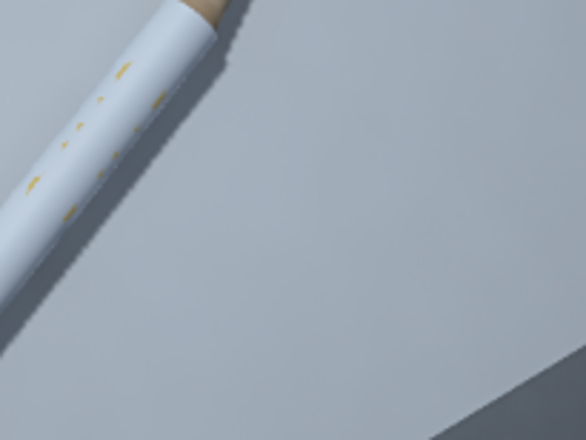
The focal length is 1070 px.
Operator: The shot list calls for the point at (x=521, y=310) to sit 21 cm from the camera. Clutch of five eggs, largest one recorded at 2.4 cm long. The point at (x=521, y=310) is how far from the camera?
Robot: 23.3 cm.
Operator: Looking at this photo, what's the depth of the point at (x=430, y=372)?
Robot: 22.7 cm.
